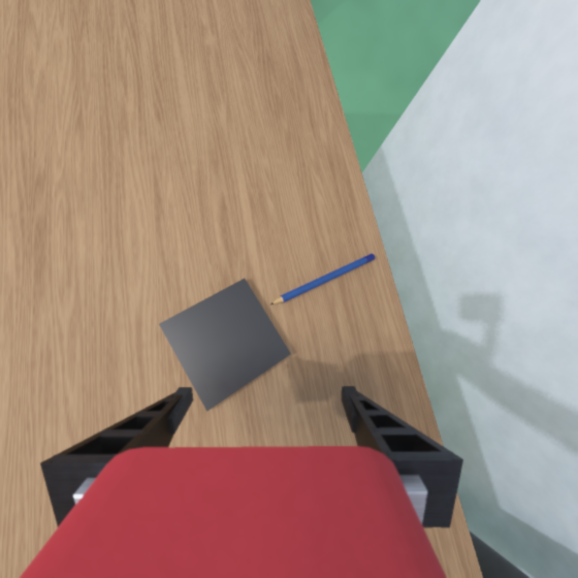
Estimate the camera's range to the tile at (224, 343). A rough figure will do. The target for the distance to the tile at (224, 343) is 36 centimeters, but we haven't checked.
Approx. 21 centimeters.
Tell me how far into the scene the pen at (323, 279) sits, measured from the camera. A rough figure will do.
Approx. 24 centimeters.
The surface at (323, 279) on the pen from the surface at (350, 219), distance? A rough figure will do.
Approx. 8 centimeters.
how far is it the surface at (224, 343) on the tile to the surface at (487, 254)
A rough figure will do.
Approx. 54 centimeters.
